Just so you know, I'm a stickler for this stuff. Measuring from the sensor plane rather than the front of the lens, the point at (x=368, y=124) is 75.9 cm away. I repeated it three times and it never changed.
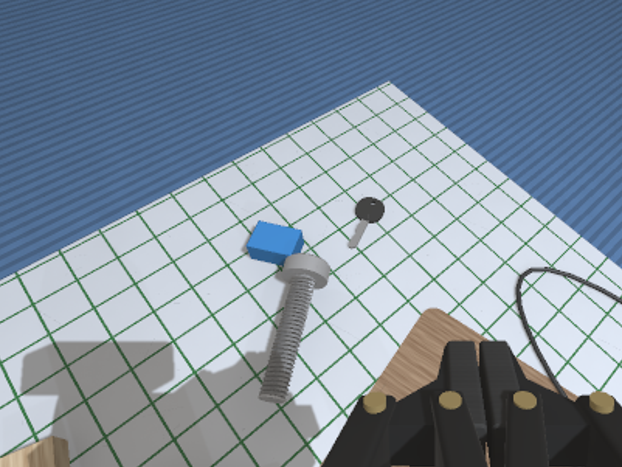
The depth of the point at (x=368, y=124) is 75.9 cm.
